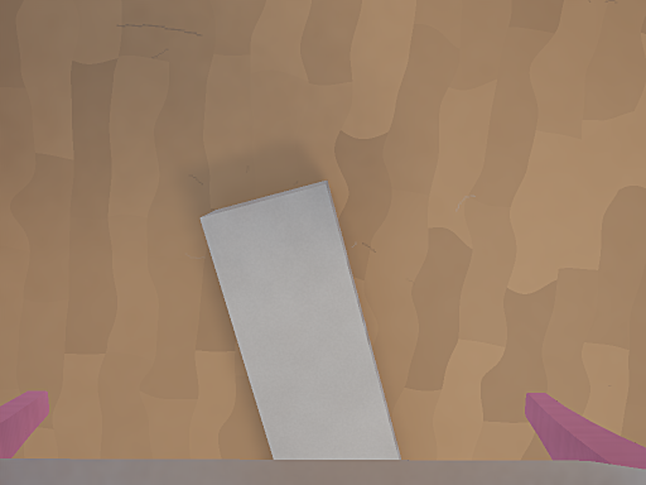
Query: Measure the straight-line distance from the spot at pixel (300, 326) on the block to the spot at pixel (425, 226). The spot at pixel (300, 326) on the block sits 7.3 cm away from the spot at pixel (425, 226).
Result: 7.3 cm
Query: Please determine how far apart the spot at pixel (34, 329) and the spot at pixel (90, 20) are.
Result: 14.4 cm
